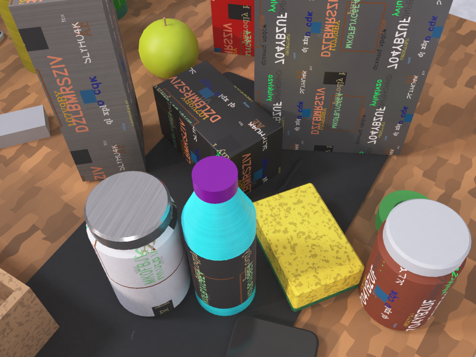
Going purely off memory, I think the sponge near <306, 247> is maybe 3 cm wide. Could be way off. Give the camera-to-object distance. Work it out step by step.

Real span ≈ 7.1 cm
Edge pixels: (268, 262), (339, 227)
Span in pixels = √((339 - 268)² + (262 - 227)²) = 79 px
Focal length ≈ 510 px
Depth = focal length × real span / span in pixels = 510 × 7.1 / 79 = 45.8 cm
